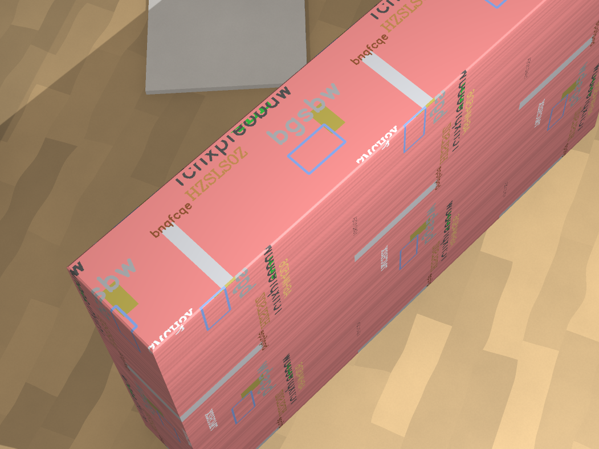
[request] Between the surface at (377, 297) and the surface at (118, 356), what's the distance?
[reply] I get 14.9 cm.
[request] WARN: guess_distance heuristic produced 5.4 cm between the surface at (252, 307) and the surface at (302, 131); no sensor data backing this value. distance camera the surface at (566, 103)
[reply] Estimated at 66.8 cm.
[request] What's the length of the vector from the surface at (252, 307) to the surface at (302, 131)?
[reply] 7.7 cm or so.
